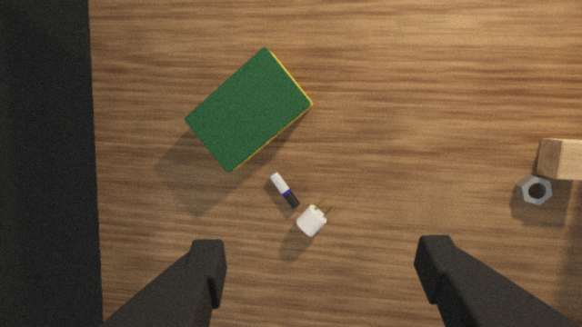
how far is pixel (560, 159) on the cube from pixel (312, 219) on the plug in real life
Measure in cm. 23.5
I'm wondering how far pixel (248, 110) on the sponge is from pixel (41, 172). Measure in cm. 56.1
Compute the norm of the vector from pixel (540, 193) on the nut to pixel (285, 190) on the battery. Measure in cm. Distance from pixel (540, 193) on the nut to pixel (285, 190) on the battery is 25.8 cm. 25.8
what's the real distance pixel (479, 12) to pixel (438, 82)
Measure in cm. 7.5
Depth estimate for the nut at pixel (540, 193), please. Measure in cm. 35.2
